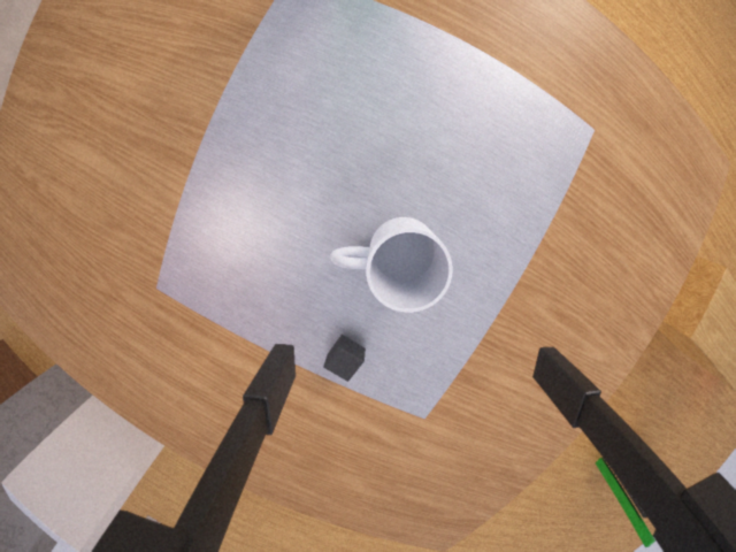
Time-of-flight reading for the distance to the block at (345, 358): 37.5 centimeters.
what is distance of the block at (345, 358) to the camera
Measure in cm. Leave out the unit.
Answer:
37.5
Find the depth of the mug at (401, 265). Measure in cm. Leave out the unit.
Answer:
37.4
